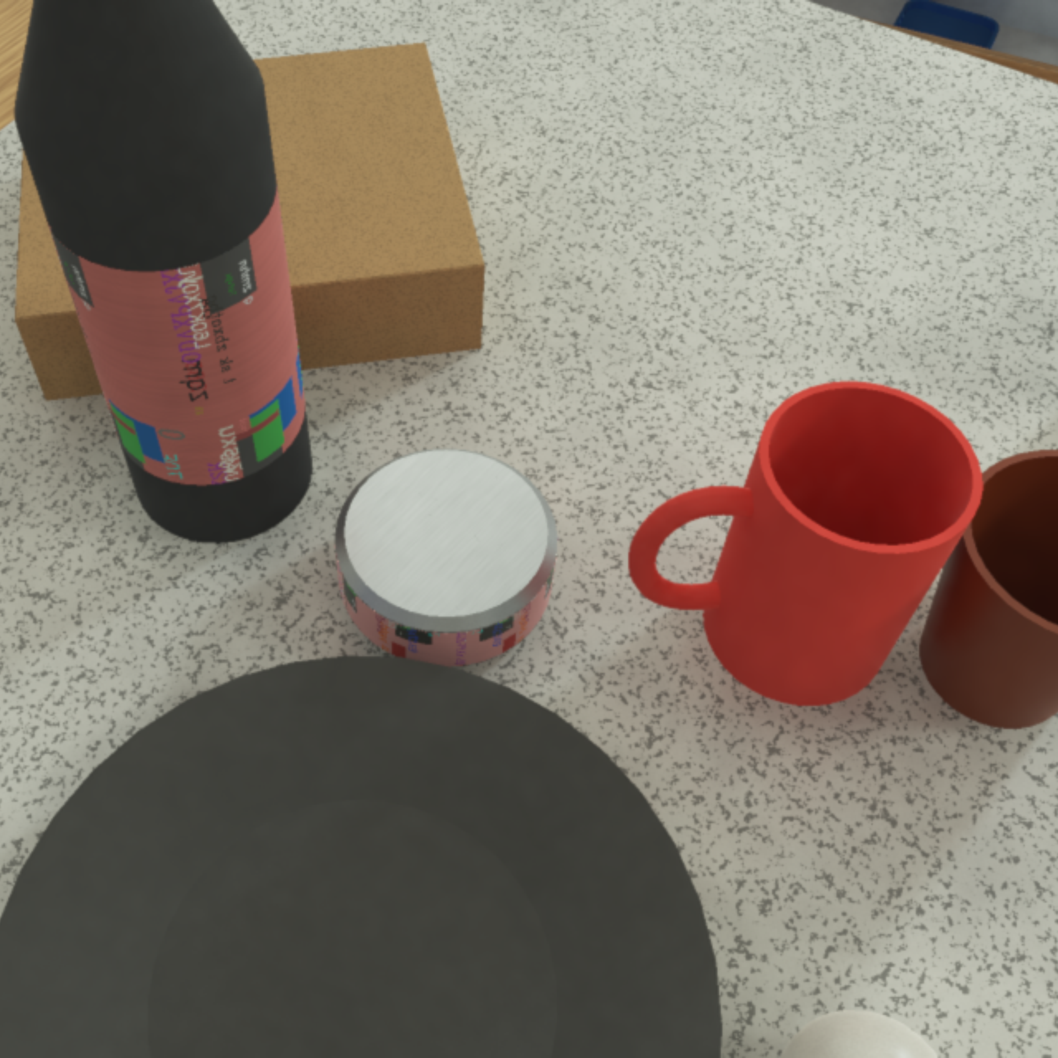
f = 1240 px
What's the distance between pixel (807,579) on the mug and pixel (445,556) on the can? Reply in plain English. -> That's roughly 5.2 inches.
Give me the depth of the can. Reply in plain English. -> It's about 18.2 inches away.
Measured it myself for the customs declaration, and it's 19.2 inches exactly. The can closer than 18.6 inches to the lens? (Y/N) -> N
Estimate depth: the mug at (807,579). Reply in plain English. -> Depth: 16.7 inches.
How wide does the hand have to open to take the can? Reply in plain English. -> 3.4 inches wide.
